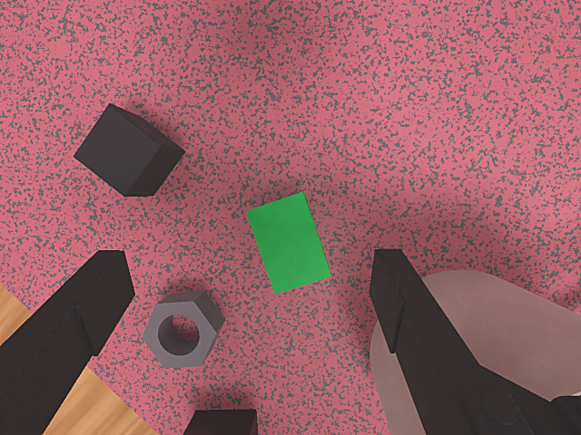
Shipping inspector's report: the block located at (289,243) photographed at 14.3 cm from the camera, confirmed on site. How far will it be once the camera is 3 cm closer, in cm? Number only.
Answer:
11.3
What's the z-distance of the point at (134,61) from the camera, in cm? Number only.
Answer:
16.4
